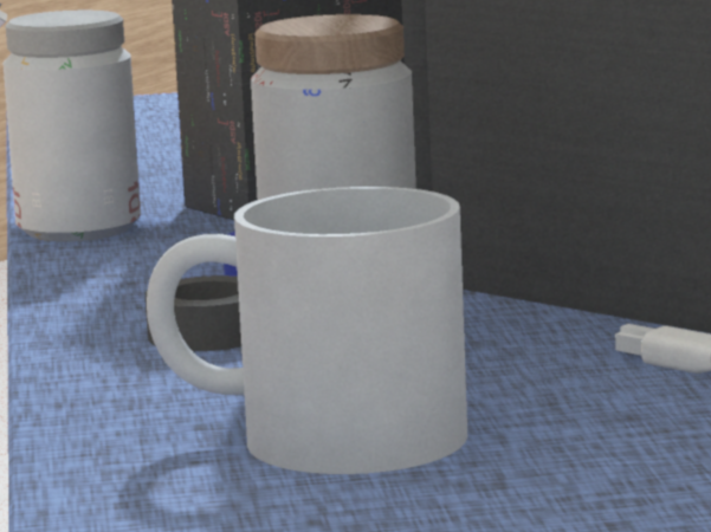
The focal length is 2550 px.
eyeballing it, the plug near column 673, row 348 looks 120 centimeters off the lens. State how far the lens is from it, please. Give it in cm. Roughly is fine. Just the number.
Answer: 97
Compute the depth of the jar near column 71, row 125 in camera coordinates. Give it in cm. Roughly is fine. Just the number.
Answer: 122
